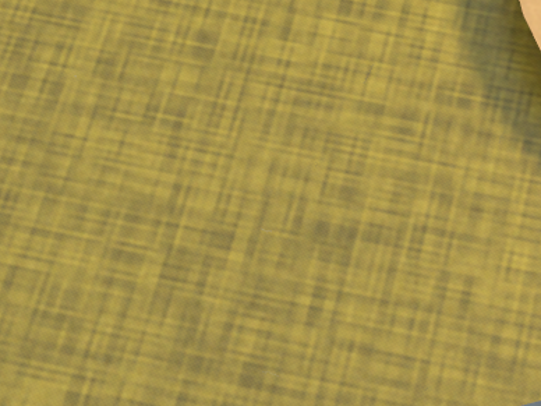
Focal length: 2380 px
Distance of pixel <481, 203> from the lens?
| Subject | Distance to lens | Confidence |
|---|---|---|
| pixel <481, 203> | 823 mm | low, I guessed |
approximately 811 mm
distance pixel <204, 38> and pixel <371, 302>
approximately 124 mm
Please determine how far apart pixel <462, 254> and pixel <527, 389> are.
approximately 55 mm
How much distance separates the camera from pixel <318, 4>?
approximately 859 mm
